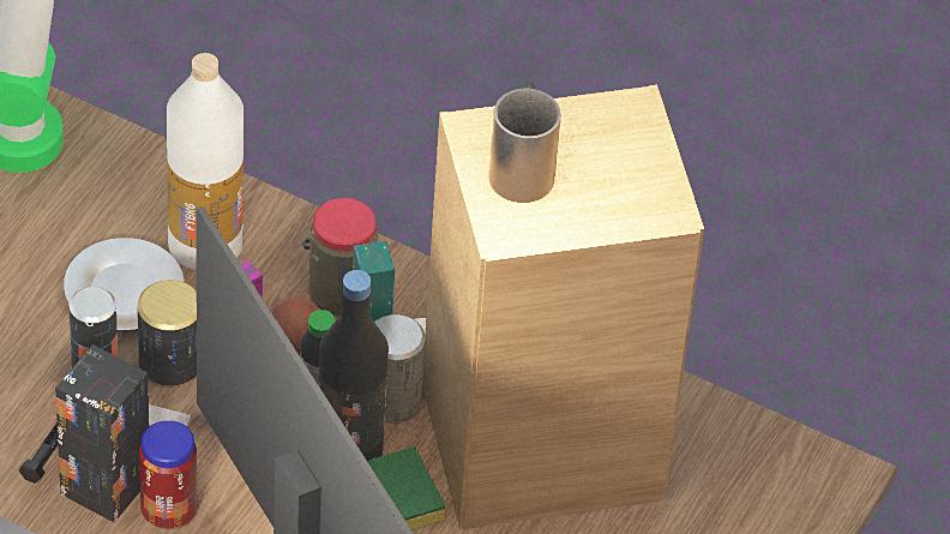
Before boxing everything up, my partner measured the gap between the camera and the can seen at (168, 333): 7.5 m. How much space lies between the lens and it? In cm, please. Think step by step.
Depth ≈ 750.0 cm (given)
No estimate is needed, so the answer is 750.0 cm.
